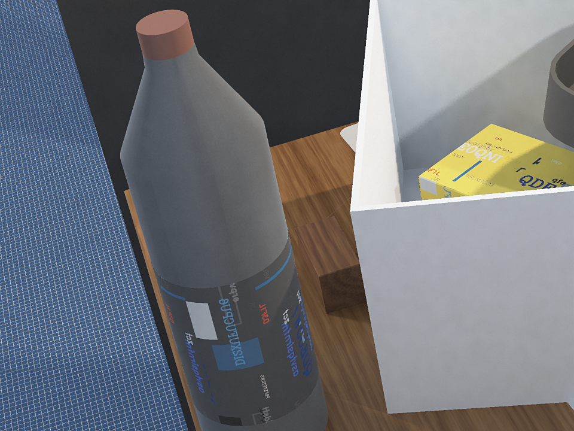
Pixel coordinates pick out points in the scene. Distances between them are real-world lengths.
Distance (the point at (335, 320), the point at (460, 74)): 0.24 meters
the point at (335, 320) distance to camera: 0.99 meters
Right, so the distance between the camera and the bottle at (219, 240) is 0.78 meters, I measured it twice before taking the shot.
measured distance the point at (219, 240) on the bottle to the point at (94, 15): 0.69 meters
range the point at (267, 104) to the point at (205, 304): 0.74 meters
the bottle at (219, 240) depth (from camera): 0.78 meters
